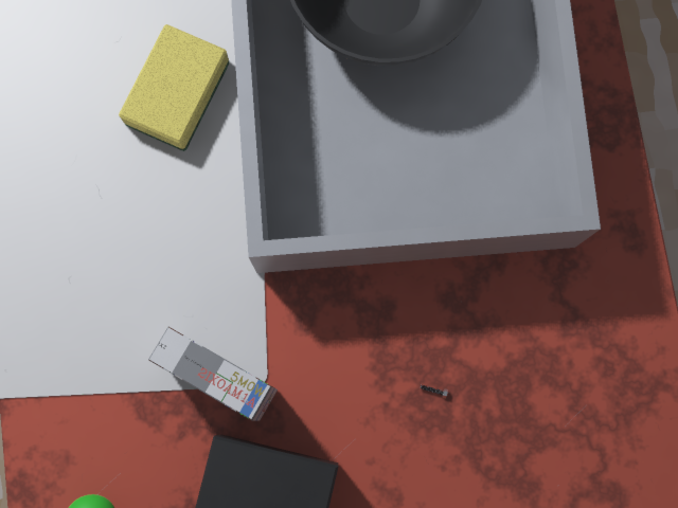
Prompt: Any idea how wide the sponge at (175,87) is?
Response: roughly 6 centimetres

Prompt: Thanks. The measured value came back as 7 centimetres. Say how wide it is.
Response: 7 centimetres

